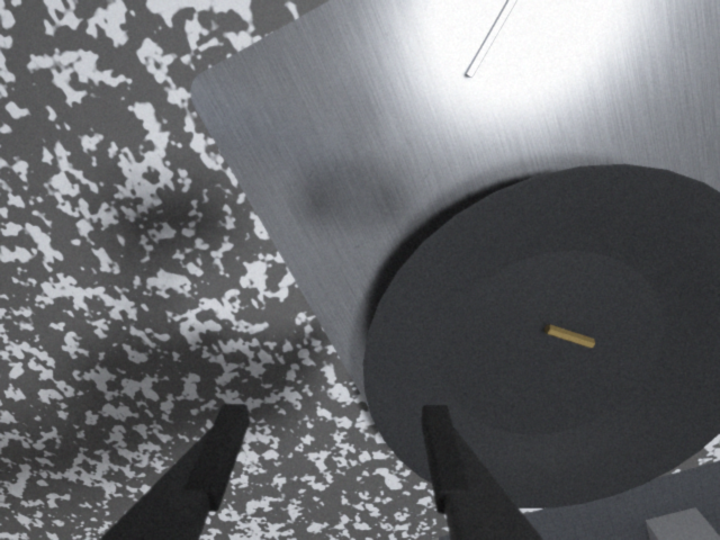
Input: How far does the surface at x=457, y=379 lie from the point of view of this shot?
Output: About 11 inches
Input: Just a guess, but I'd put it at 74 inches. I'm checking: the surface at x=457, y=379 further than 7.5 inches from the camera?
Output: Yes
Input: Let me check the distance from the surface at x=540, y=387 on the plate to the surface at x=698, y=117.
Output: About 7.5 inches
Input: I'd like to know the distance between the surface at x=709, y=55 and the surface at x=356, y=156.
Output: About 7.5 inches
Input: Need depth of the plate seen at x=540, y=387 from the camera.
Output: About 11 inches
